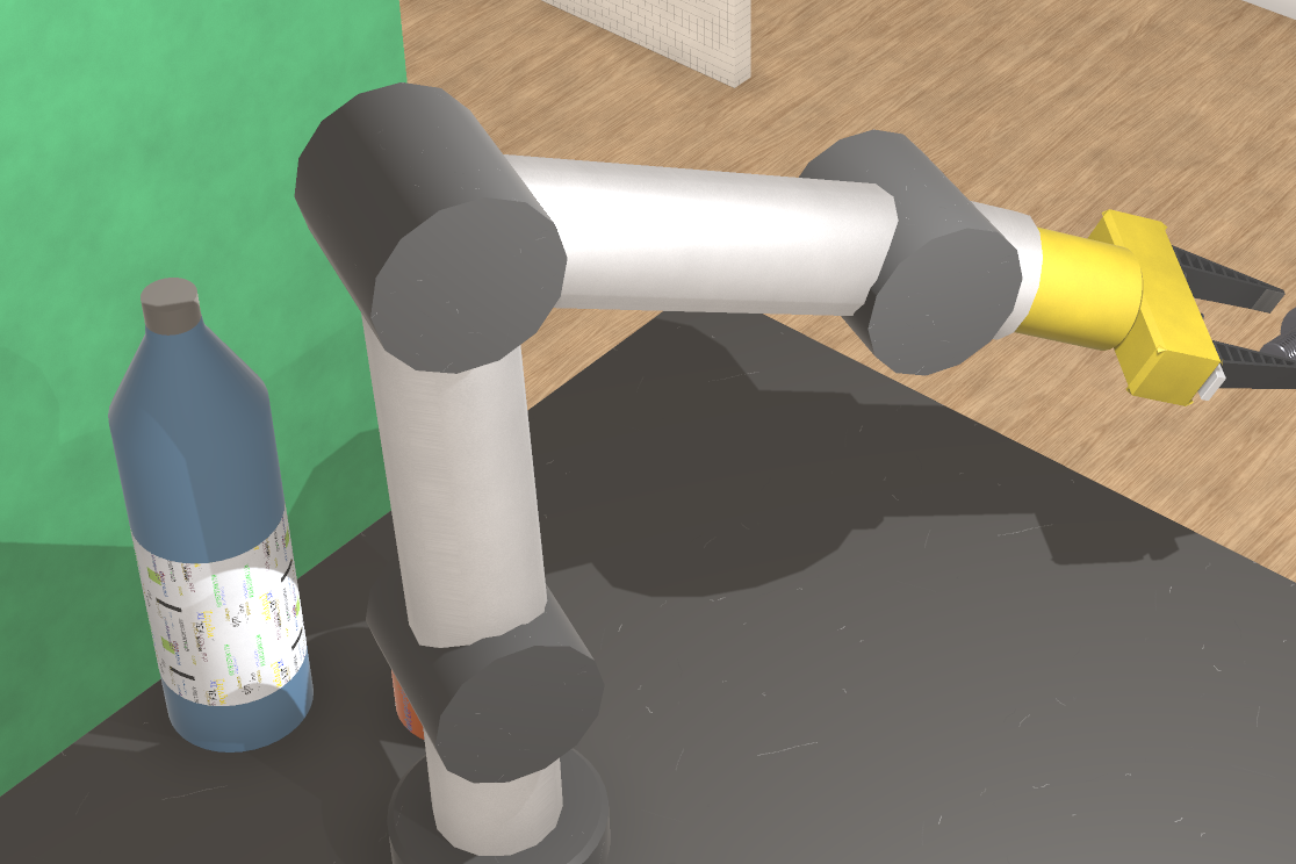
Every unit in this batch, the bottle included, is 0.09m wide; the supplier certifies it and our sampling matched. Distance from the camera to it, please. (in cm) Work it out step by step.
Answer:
Real size = 9.0 cm (from the question)
Opposite edges: (130, 527), (284, 501)
Size in pixels = sqrt((284 - 130)^2 + (527 - 501)^2) = 156 px
Focal length ≈ 2660 px
Distance from the camera = focal length * real size / size in pixels = 2660 * 9.0 / 156 = 153.5 cm
